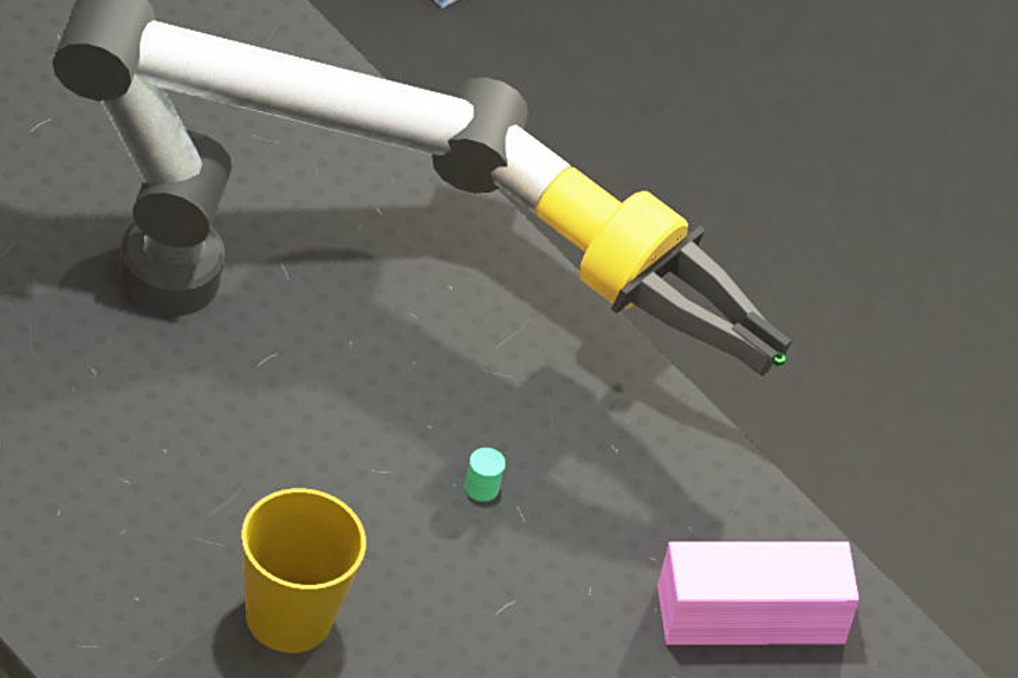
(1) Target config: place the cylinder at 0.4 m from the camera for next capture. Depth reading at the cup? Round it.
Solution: 4.2 m.
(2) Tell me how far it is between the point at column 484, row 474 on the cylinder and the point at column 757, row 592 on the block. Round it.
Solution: 0.2 m.
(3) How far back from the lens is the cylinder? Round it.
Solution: 4.3 m.
